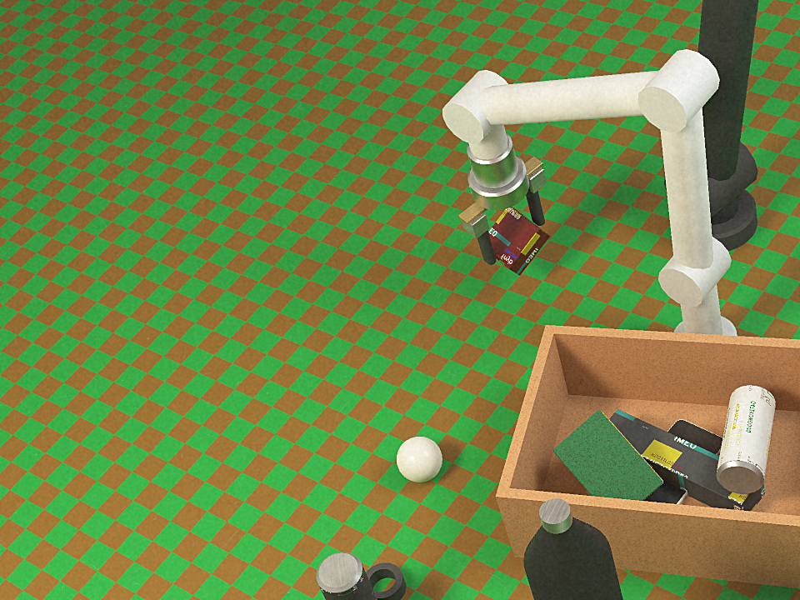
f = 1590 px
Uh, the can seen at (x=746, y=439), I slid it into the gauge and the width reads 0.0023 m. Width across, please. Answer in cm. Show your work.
0.0023 m can't be right, so I'll go by the picture.
Distance ≈ 181.7 cm
Endpoints: (723, 435), (769, 443)
Span in pixels = √((769 − 723)² + (443 − 435)²) = 47 px
True span = distance × span in pixels / focal length = 181.7 × 47 / 1590 = 5.4 cm
